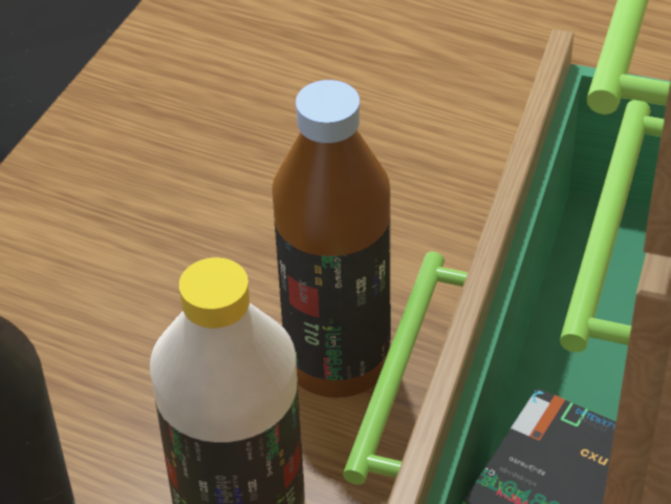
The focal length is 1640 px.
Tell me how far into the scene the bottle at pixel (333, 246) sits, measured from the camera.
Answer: 0.803 m or so.
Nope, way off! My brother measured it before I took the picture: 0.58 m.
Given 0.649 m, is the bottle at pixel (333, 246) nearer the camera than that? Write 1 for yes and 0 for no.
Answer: 1
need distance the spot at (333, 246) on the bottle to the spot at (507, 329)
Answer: It comes to 0.069 m.
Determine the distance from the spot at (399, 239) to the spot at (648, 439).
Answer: 0.367 m
